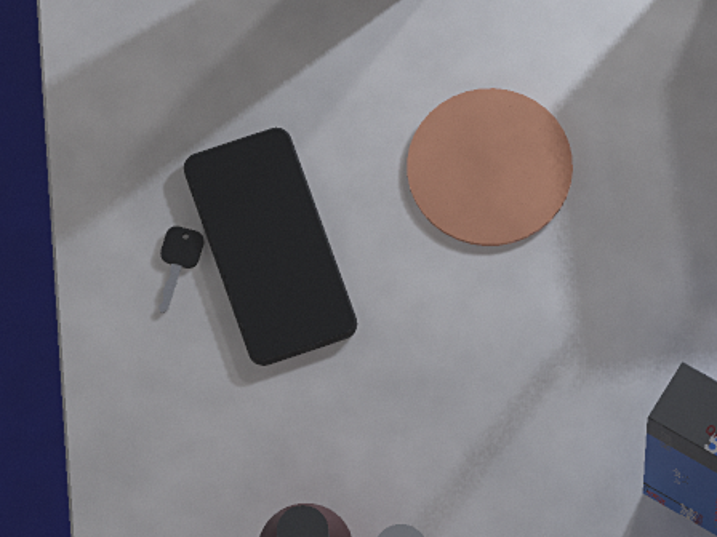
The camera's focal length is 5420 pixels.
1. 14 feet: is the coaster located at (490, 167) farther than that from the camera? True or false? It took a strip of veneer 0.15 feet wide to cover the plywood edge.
False
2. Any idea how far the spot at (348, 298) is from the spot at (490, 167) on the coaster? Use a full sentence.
The straight-line distance between the spot at (490, 167) on the coaster and the spot at (348, 298) is 0.4 feet.
